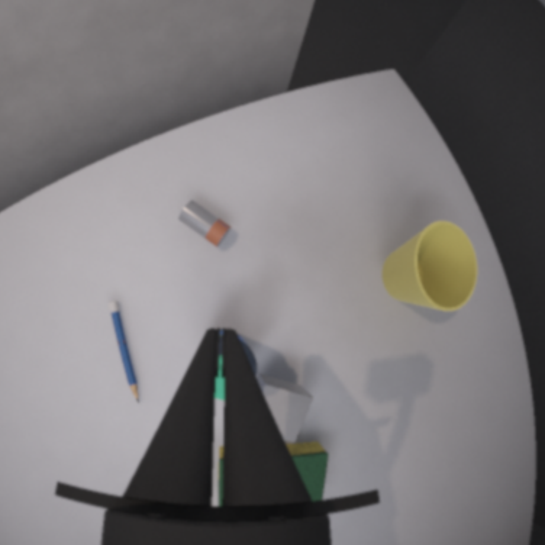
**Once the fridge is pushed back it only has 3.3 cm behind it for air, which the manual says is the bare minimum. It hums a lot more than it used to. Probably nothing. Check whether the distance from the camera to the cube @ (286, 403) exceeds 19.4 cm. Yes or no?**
Yes

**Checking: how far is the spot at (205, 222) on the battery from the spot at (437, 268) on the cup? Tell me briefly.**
Approximately 27.2 cm.

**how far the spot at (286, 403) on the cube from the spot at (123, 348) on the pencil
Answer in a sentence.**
It comes to 17.1 cm.

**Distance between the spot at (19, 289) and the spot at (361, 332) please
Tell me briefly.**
Approximately 40.4 cm.

